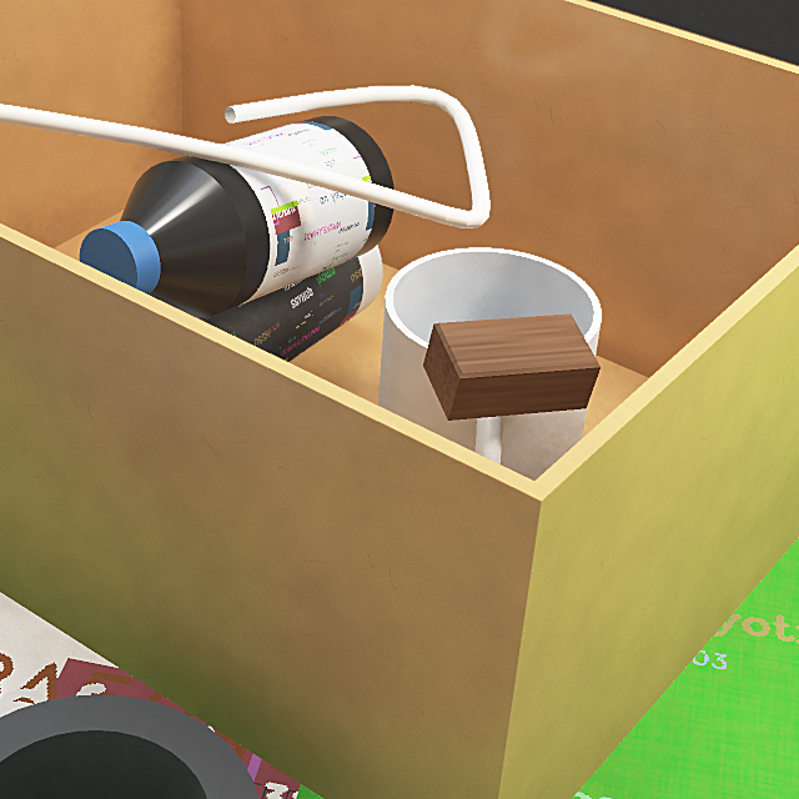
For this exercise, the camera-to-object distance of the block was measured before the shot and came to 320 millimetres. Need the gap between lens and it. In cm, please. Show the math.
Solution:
Depth = 32.0 cm, as given
There's nothing to calculate: the depth is 32.0 cm.
